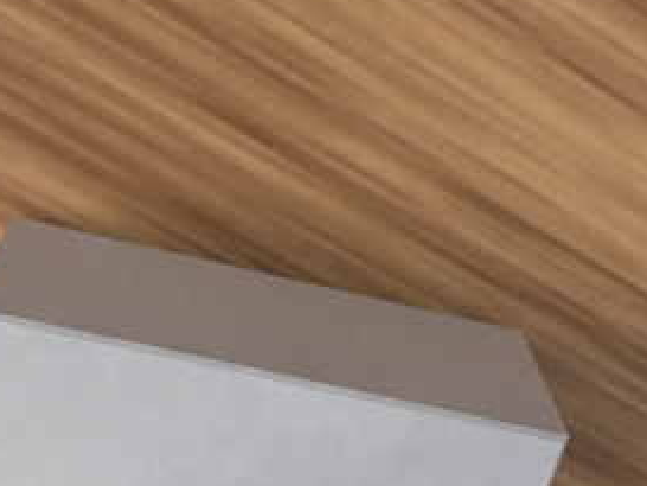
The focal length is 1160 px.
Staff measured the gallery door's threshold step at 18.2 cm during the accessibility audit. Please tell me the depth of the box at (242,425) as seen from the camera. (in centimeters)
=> About 15.9 cm
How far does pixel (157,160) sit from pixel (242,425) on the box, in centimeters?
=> About 4.8 cm
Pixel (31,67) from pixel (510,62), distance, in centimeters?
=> About 7.3 cm
